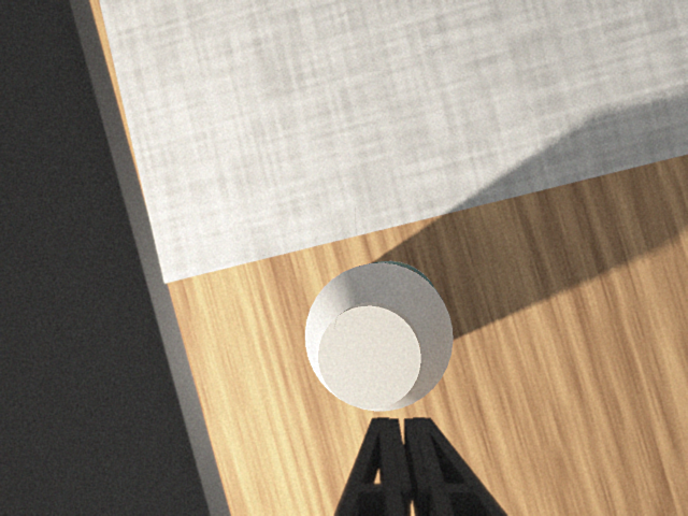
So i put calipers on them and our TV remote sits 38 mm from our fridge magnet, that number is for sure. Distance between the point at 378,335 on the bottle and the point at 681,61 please Around 227 mm.
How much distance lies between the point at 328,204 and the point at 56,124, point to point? Around 715 mm.
